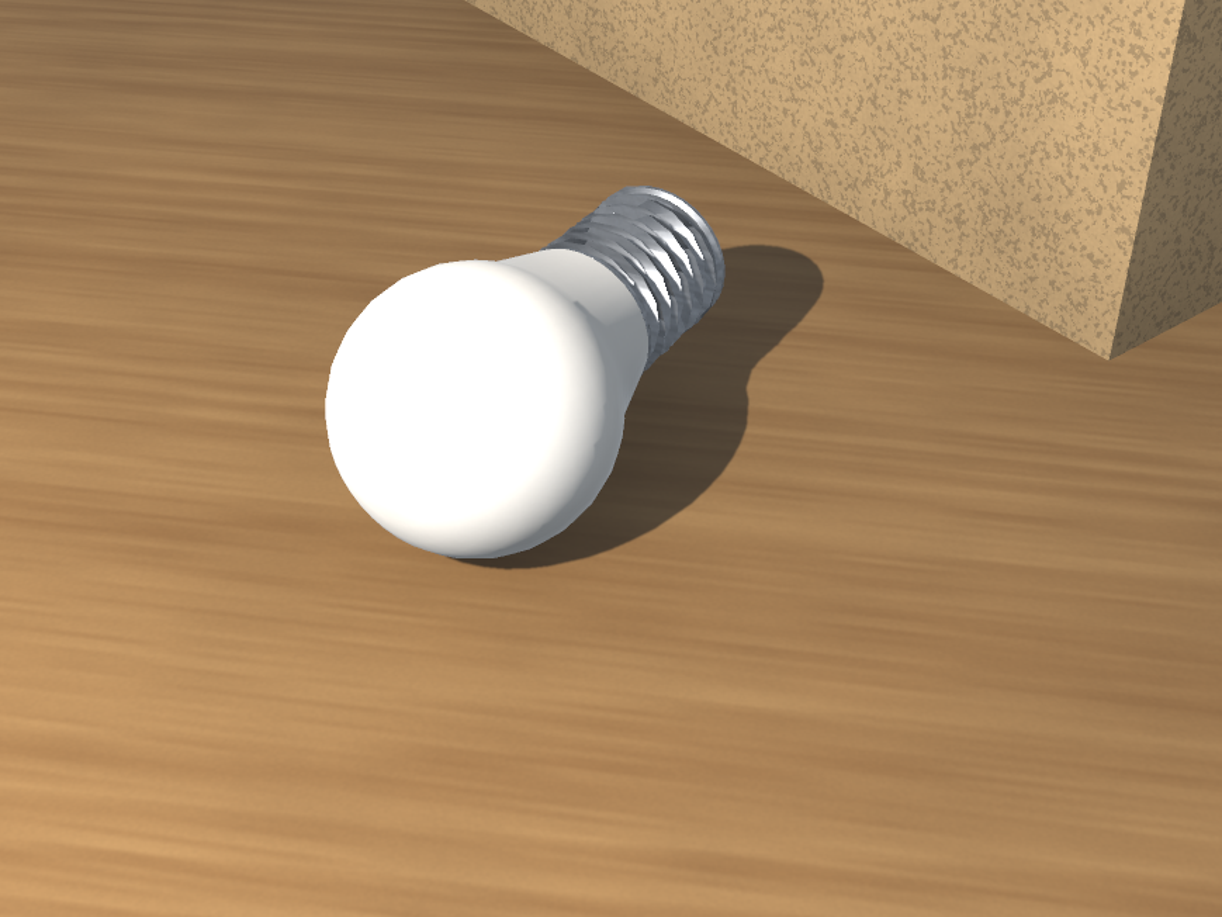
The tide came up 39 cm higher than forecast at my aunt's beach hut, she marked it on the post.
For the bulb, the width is 4 cm.
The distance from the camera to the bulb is 25 cm.
